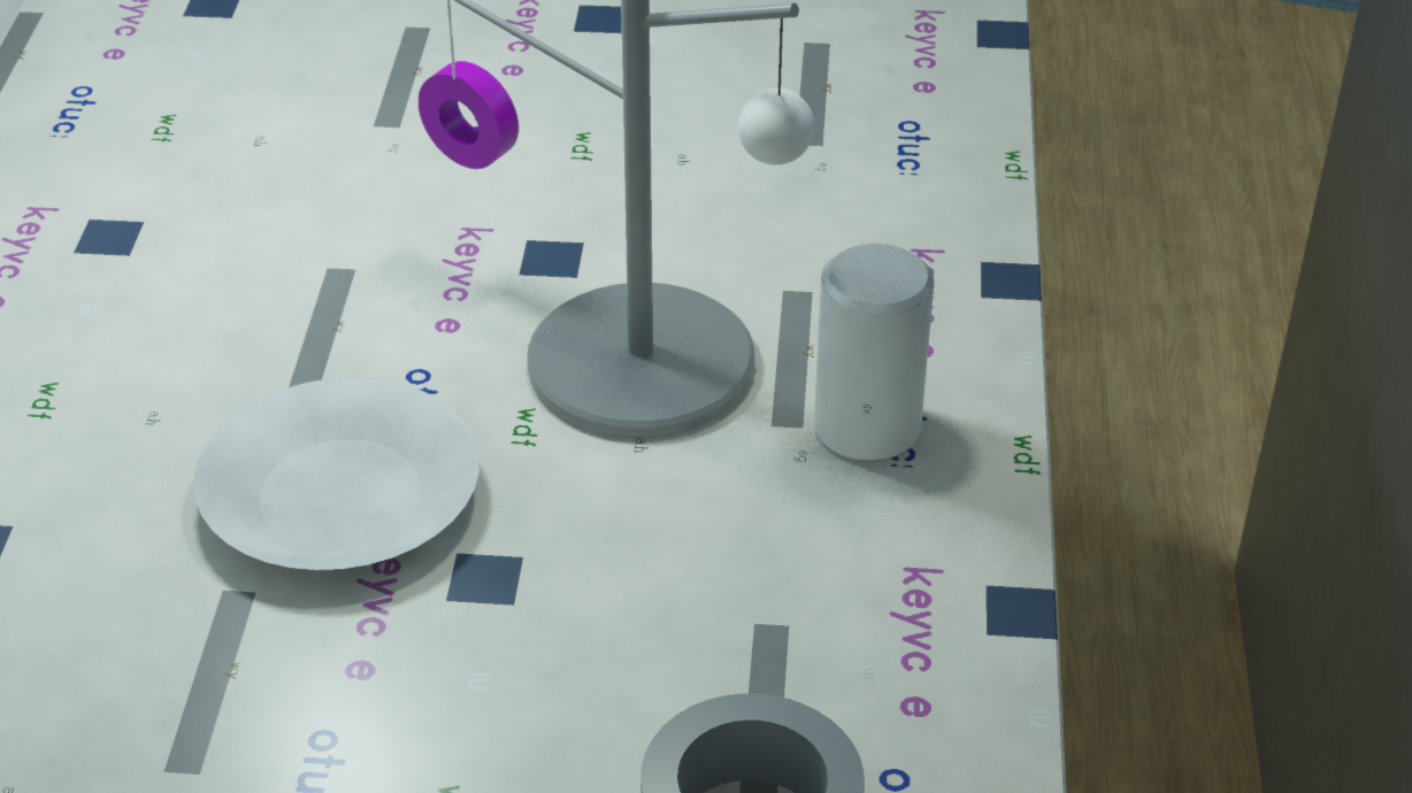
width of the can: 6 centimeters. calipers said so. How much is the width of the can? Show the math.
Physical size ≈ 6.0 cm (your figure)
There's nothing to calculate: the width is 6.0 cm.
